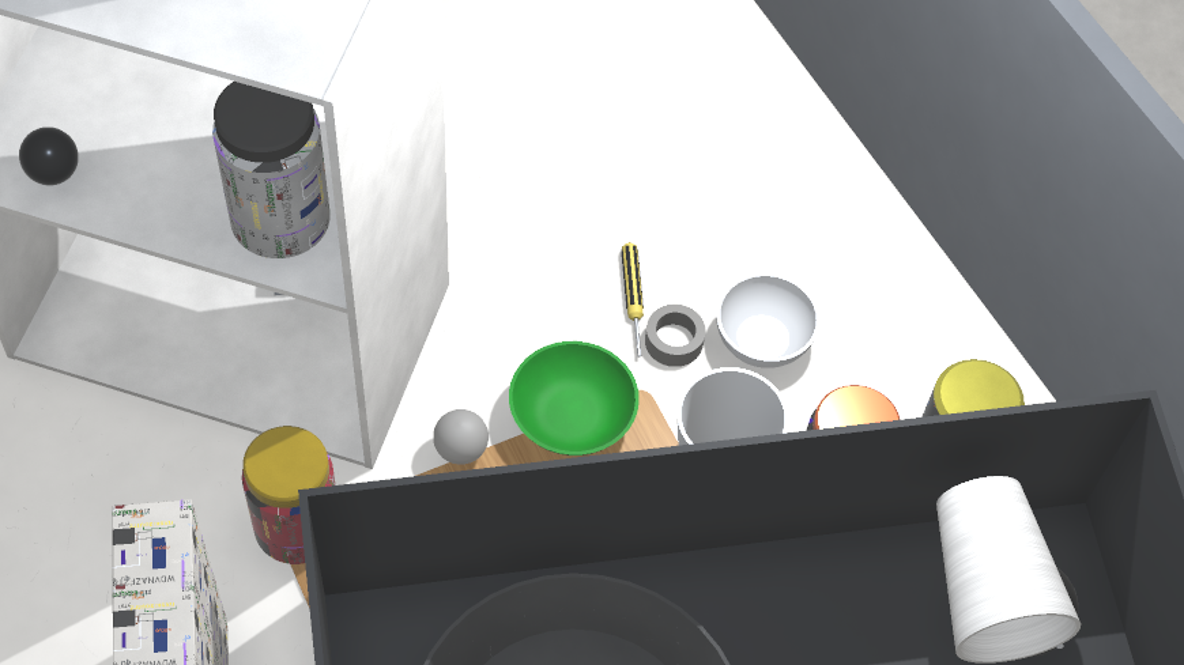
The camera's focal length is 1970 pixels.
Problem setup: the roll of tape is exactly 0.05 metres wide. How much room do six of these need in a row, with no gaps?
0.3 metres
